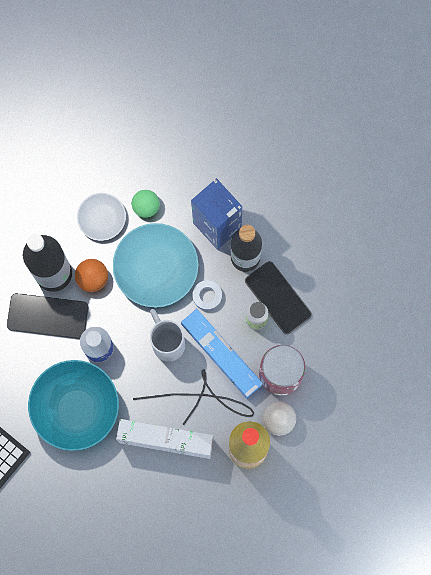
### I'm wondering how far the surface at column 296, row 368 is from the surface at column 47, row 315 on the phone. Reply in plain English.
The straight-line distance between the surface at column 47, row 315 on the phone and the surface at column 296, row 368 is 0.52 meters.

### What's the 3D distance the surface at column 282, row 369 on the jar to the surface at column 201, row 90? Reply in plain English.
The vector from the surface at column 282, row 369 on the jar to the surface at column 201, row 90 has a length of 0.63 meters.

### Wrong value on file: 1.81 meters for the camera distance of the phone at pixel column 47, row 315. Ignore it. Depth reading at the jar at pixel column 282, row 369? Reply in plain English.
The jar at pixel column 282, row 369 sits 2.91 meters from the camera.

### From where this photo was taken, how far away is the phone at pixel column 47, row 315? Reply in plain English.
The depth at the phone at pixel column 47, row 315 is 3.05 meters.

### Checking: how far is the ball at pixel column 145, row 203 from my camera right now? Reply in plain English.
The ball at pixel column 145, row 203 has a depth from the camera of 3.04 meters.

